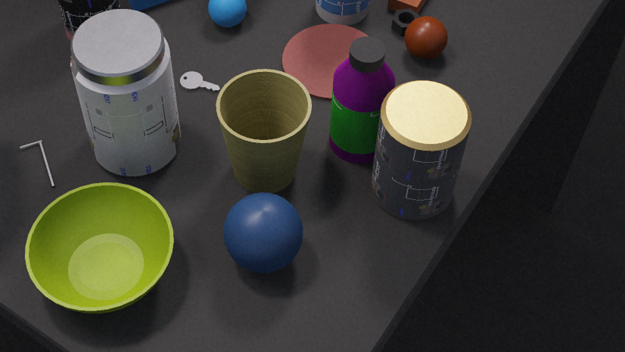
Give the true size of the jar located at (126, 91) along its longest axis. about 154 millimetres
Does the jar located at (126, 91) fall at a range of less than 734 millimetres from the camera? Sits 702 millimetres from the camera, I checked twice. yep
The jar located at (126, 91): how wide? about 75 millimetres
